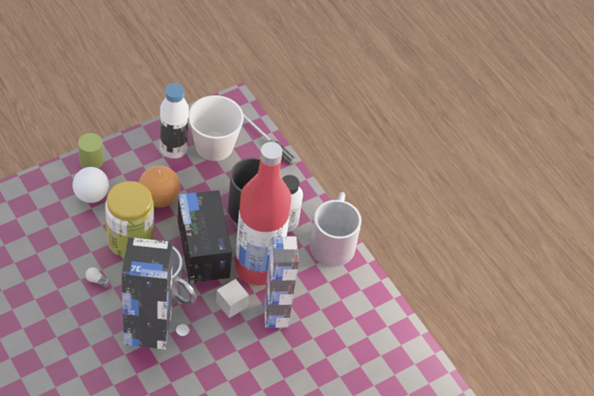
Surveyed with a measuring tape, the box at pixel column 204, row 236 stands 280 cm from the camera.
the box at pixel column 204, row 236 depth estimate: 280 cm
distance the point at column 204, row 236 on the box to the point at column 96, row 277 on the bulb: 25 cm
